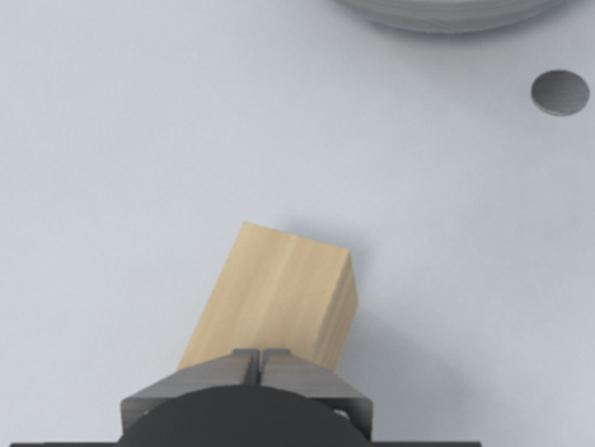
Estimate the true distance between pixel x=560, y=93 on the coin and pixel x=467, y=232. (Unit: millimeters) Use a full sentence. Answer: As the crow flies, pixel x=560, y=93 on the coin to pixel x=467, y=232 is 72 mm.
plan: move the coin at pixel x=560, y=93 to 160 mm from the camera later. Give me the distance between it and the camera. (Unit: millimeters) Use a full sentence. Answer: The coin at pixel x=560, y=93 sits 265 mm from the camera.
